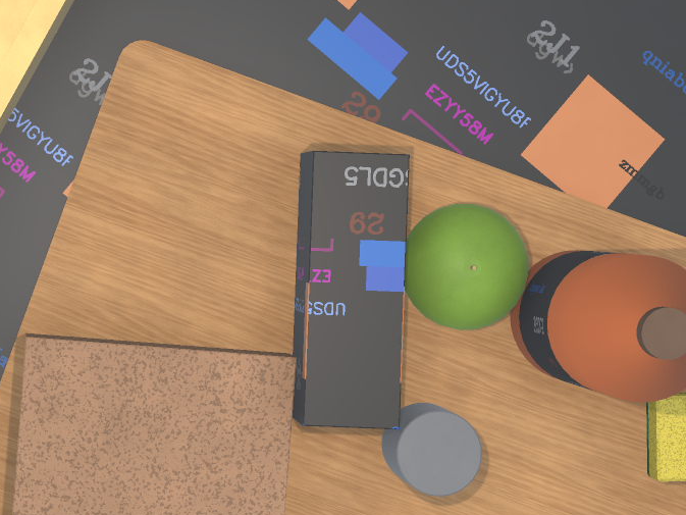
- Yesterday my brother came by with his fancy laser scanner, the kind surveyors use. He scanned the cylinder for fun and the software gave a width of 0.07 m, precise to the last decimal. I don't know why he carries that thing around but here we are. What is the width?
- 0.07 m
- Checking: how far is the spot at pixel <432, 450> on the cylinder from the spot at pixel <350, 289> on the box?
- approximately 0.14 m
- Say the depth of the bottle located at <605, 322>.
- approximately 2.26 m
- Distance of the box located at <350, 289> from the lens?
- approximately 2.45 m
